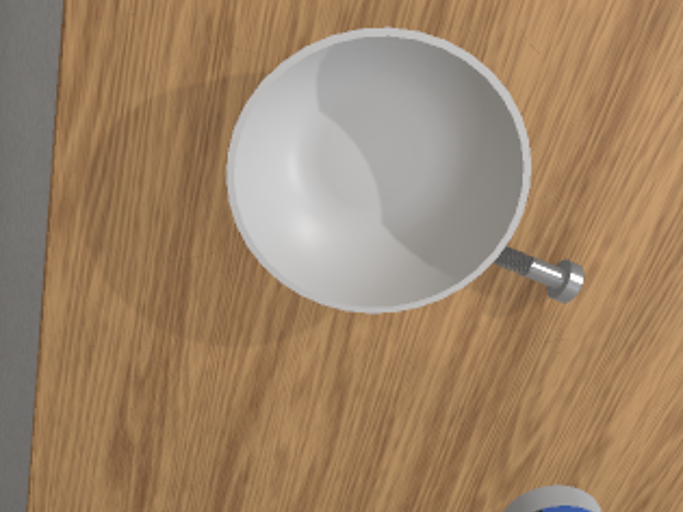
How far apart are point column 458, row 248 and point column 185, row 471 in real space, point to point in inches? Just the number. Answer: 7.9
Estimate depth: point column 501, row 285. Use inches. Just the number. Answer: 13.8
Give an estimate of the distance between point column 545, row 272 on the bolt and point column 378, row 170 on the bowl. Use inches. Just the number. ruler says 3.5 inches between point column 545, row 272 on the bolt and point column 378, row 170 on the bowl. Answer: 3.5
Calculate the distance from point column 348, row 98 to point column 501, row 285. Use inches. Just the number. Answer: 4.6
